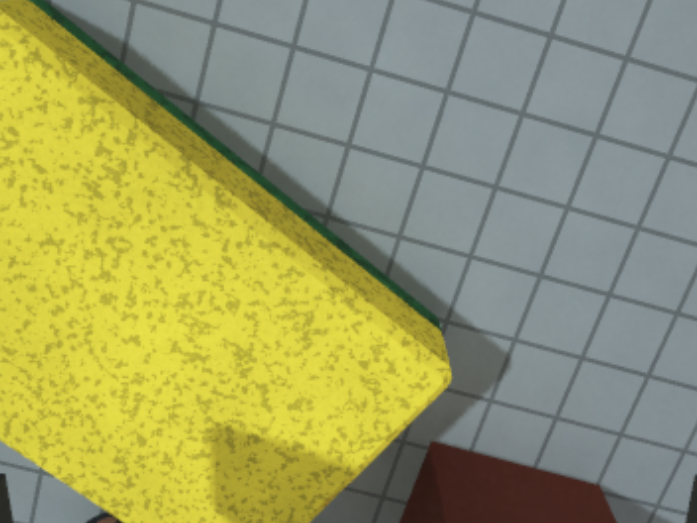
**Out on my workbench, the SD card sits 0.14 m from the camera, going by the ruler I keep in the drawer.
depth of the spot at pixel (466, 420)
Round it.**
0.2 m or so.

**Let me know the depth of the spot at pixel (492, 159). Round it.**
Roughly 0.18 m.

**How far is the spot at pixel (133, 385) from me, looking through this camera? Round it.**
About 0.17 m.

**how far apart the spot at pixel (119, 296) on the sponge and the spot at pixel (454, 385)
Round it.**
Close to 0.08 m.

